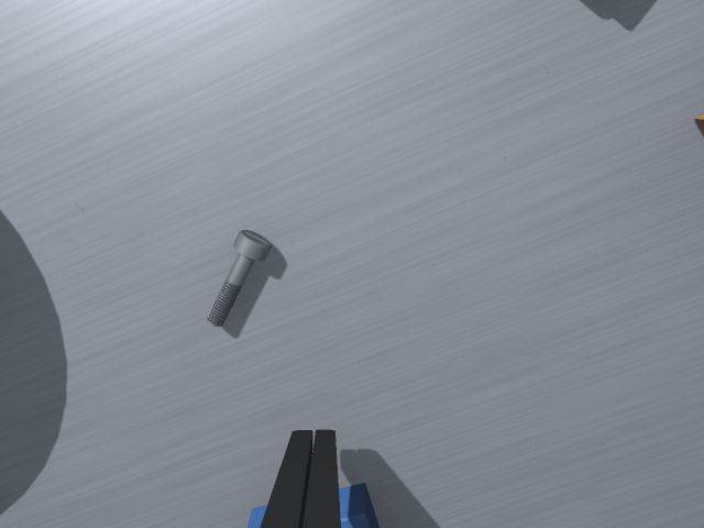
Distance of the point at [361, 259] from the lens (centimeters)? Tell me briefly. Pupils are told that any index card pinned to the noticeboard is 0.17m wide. About 18.3 cm from the camera.
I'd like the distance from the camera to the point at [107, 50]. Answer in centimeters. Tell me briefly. 16.7 cm or so.
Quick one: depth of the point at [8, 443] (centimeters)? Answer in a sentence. That's 20.6 cm.
